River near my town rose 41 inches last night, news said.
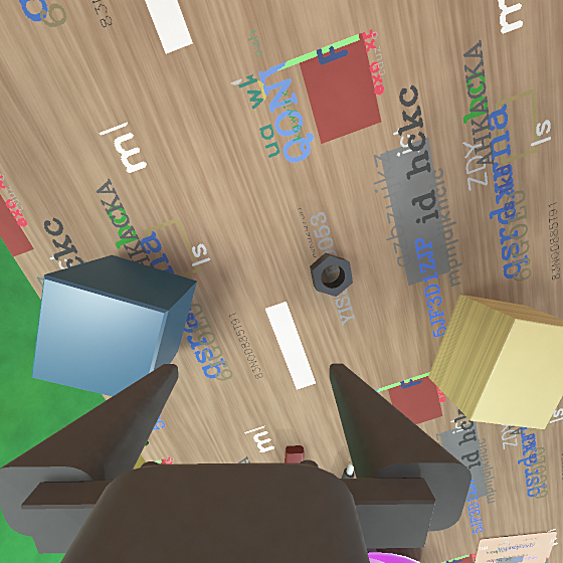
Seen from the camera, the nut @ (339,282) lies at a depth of 7 inches.
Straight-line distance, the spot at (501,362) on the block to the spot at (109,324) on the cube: 9 inches.
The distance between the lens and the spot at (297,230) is 7 inches.
